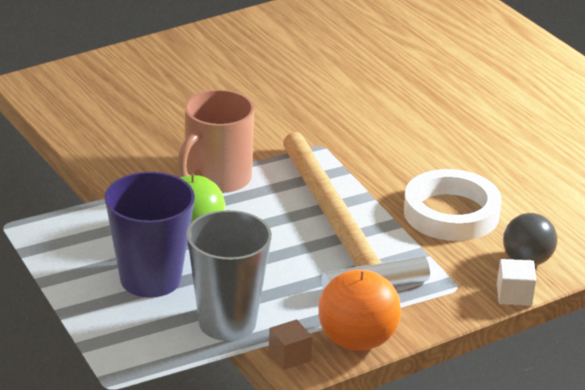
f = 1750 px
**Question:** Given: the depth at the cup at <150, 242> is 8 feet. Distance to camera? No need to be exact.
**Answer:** 8 feet

